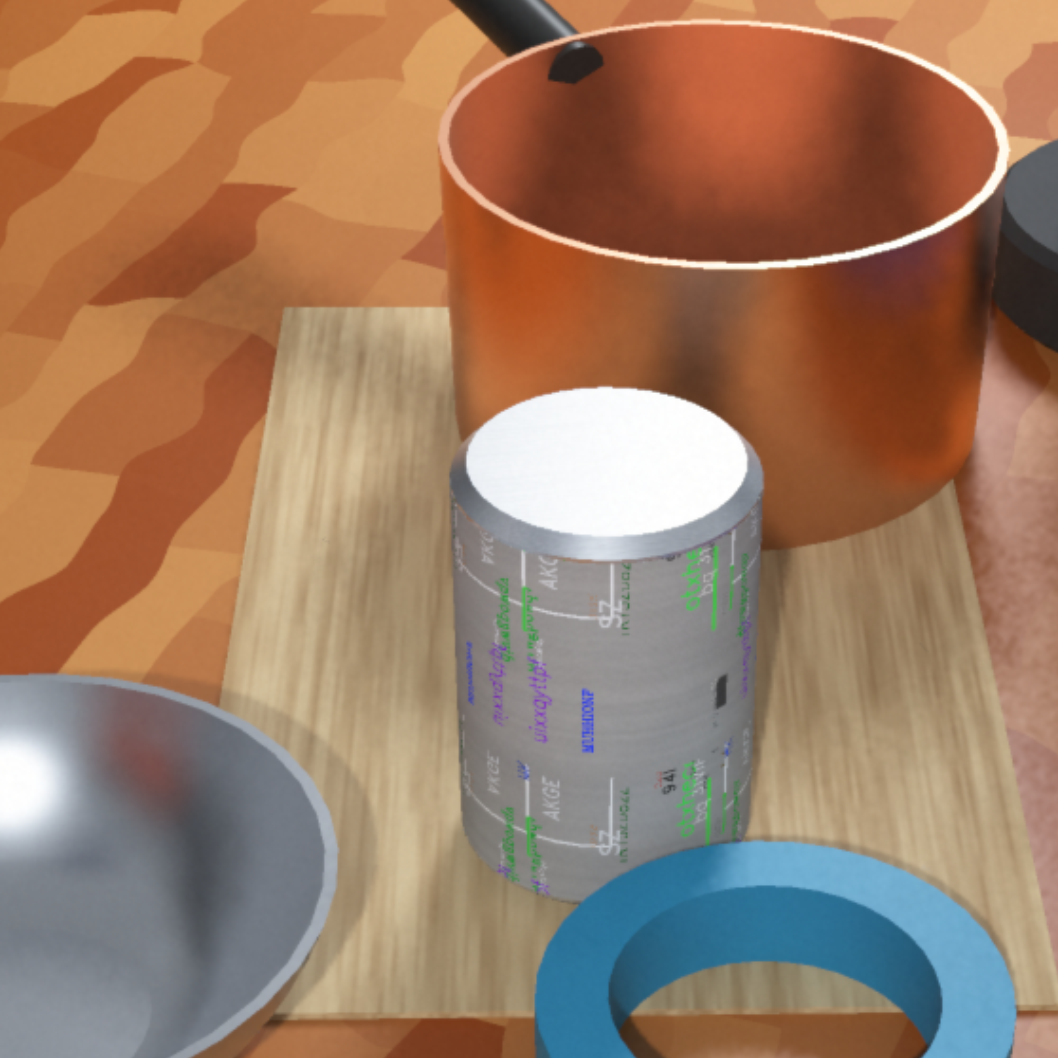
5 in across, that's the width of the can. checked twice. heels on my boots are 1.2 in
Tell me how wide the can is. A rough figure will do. 5 in
